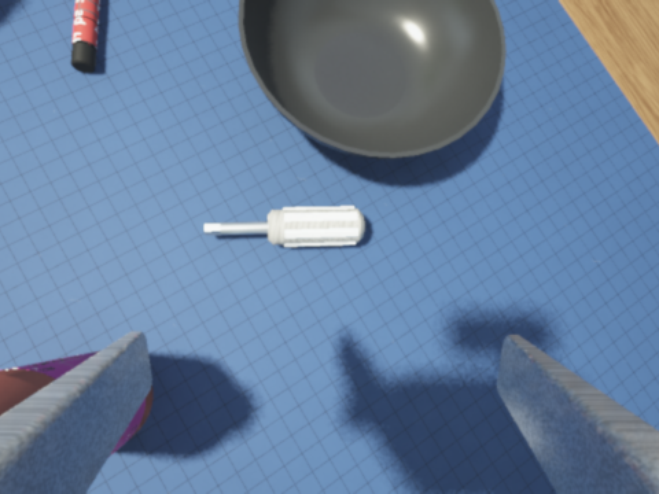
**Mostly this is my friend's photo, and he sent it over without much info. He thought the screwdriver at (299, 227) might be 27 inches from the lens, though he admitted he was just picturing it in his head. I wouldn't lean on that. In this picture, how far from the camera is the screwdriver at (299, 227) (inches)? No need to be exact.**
10 inches

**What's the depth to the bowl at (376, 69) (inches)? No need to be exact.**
12 inches

